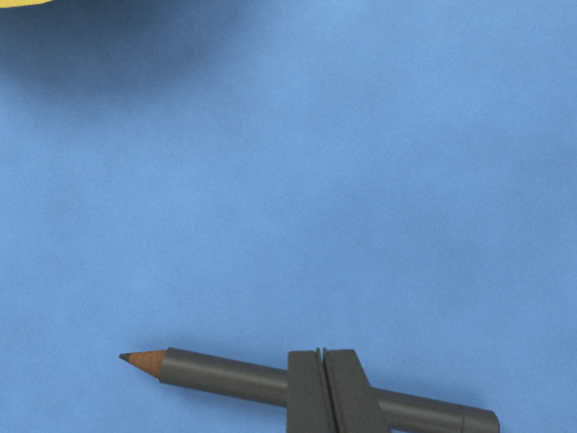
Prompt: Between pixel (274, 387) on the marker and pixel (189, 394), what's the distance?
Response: About 3.9 cm.

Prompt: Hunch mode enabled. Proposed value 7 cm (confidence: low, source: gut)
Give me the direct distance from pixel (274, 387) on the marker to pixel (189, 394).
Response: About 3.9 cm.

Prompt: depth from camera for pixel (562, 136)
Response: About 17.5 cm.

